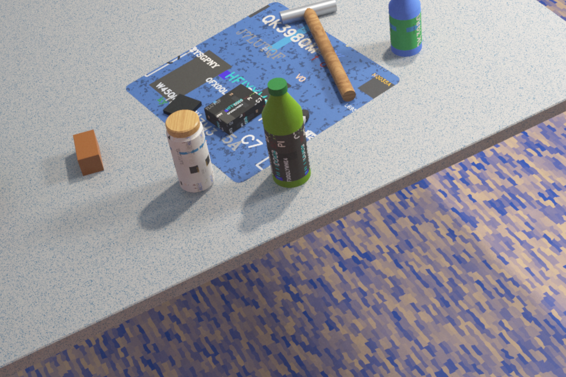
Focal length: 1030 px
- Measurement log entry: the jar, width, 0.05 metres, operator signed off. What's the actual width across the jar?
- 0.05 metres
